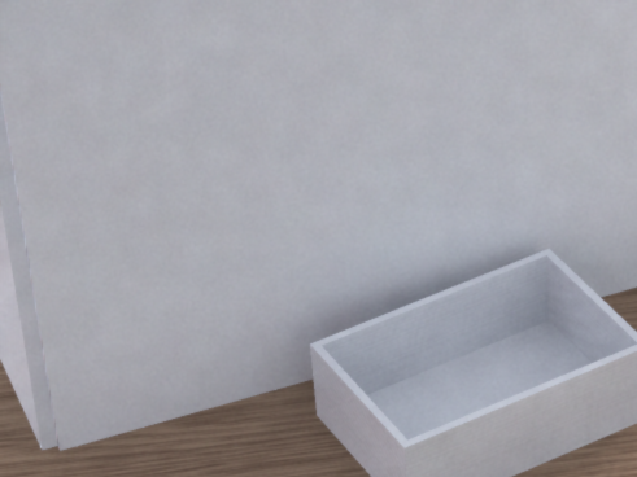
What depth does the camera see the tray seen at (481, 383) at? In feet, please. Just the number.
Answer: 4.5
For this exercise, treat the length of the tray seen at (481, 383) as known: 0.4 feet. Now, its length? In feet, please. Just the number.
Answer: 0.4
